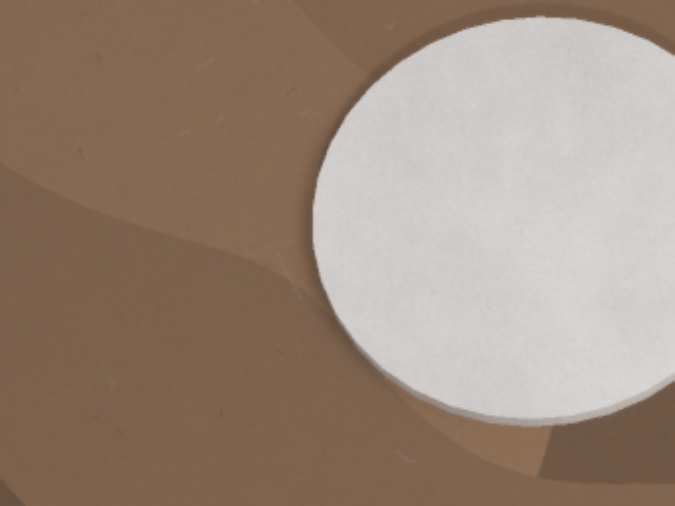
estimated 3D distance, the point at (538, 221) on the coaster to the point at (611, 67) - 3.9 centimetres.
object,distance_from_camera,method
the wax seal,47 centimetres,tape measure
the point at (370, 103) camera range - 57.9 centimetres.
